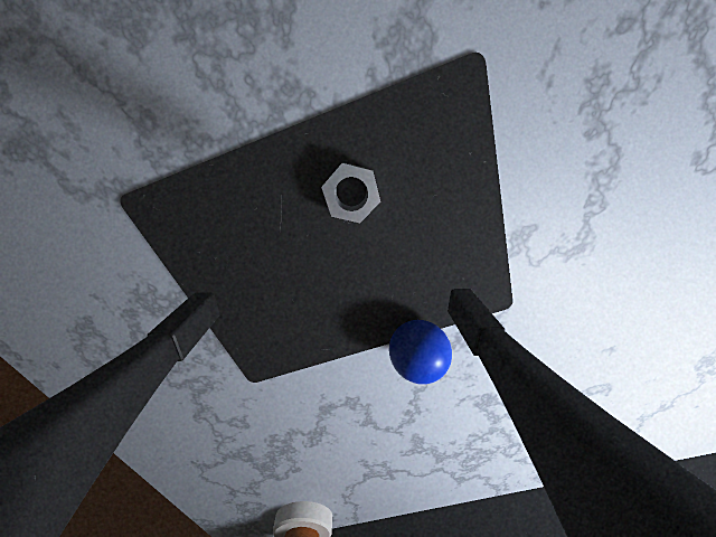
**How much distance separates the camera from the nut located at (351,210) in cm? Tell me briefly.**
Around 19.3 cm.

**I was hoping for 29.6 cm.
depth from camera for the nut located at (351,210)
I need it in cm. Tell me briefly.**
I'd estimate 19.3 cm.

